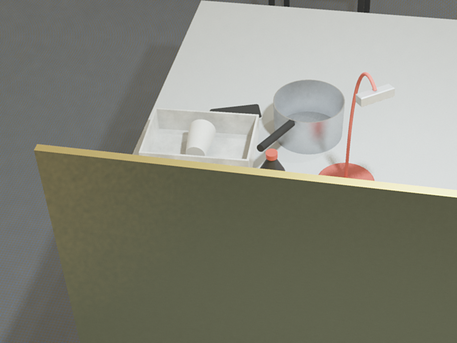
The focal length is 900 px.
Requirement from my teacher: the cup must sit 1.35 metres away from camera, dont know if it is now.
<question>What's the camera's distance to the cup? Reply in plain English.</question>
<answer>It's about 2.47 metres away.</answer>
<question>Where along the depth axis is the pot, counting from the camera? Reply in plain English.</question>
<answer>2.64 metres from the camera.</answer>
